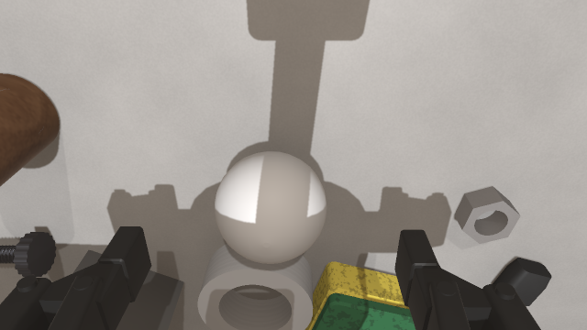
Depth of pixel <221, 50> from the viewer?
0.133 metres.

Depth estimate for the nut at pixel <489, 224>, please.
0.163 metres.

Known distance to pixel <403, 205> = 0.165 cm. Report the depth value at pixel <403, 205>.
Roughly 0.165 metres. The 0.165 cm figure must have the wrong number or unit.

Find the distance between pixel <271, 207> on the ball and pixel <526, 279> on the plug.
0.123 metres.

